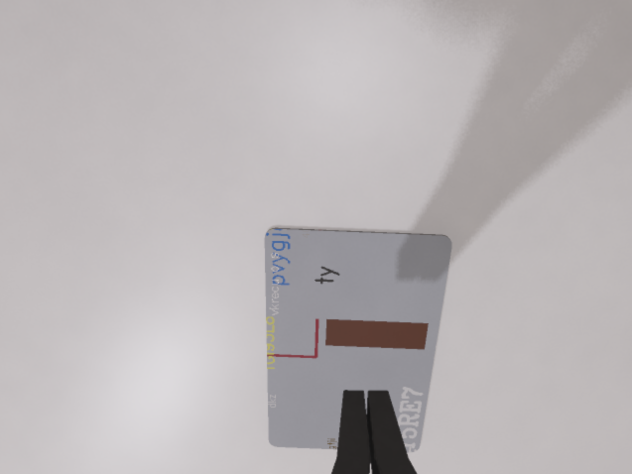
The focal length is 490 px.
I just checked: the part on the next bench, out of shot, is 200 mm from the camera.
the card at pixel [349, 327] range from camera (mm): 152
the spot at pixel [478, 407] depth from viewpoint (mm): 165
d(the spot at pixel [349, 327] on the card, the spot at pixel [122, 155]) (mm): 83
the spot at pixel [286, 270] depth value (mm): 144
